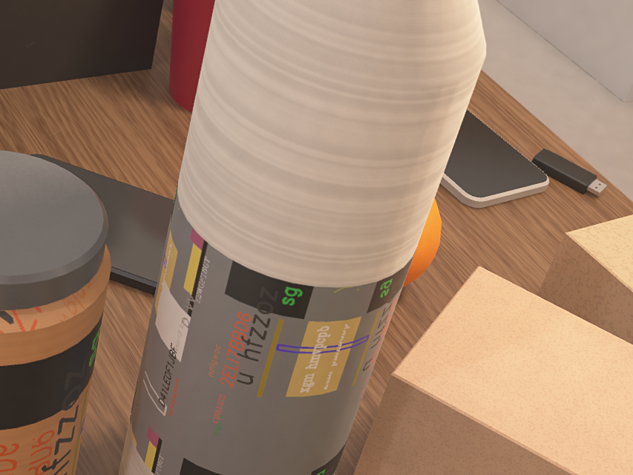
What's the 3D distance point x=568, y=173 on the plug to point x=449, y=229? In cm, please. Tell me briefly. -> approx 12.1 cm
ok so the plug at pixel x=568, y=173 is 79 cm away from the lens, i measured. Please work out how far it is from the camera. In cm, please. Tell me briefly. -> 79 cm.
